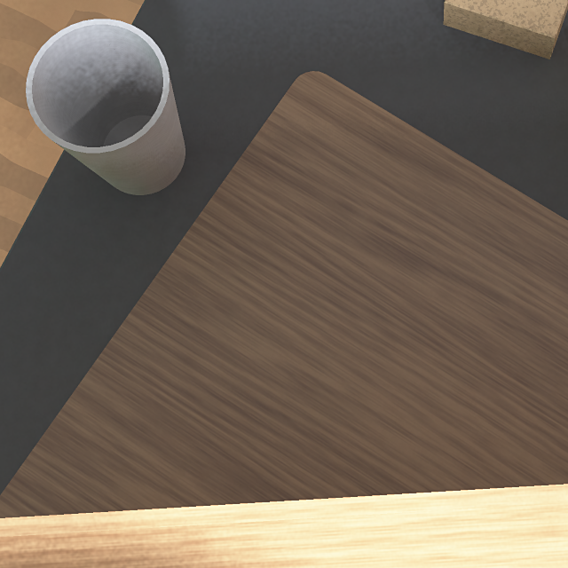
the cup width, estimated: 6.9 cm
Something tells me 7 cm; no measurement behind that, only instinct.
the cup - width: 6.9 cm
